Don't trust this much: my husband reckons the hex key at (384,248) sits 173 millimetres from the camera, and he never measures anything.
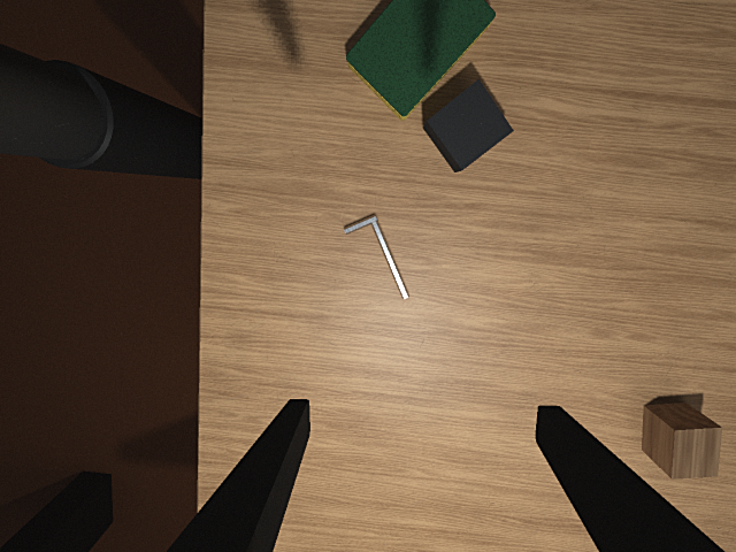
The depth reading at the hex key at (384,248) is 371 millimetres.
